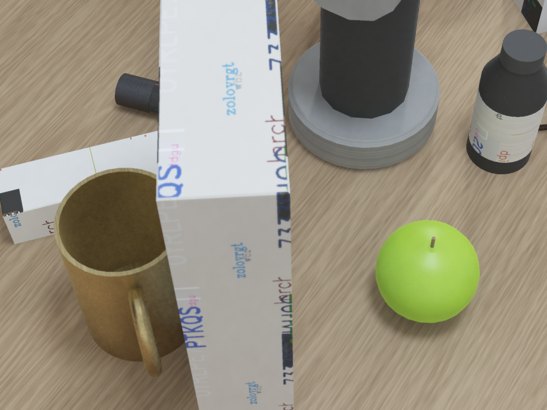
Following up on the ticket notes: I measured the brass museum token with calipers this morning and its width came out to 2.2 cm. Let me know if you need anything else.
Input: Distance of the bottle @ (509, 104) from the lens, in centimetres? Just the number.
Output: 72.4
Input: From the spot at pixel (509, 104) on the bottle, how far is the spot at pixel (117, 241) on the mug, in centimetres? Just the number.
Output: 28.9
